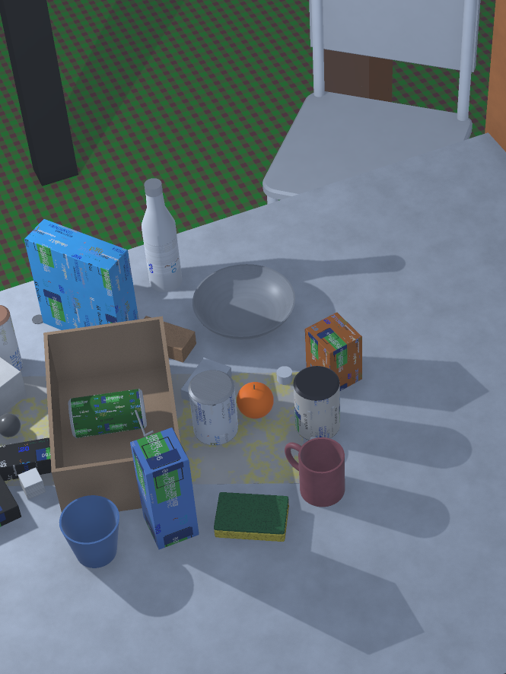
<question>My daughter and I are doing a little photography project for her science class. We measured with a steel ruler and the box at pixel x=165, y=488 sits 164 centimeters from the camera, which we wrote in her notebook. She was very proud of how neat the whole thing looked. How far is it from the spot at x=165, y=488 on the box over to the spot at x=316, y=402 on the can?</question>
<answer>24 centimeters</answer>
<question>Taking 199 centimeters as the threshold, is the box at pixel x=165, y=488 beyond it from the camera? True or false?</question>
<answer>False</answer>
